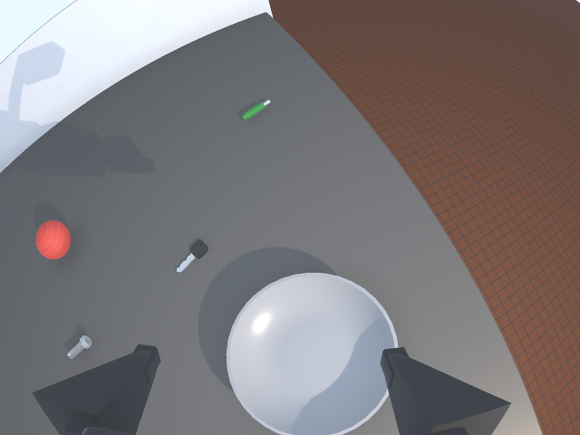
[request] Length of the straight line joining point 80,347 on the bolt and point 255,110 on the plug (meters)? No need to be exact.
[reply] 0.38 metres
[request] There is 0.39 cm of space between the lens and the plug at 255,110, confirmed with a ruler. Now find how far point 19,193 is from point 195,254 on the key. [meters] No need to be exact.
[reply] 0.51 metres
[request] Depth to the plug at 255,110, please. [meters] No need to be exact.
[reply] 0.39 cm can't be right. It looks like about 0.39 metres.
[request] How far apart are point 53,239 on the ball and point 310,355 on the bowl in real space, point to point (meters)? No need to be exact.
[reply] 0.36 metres
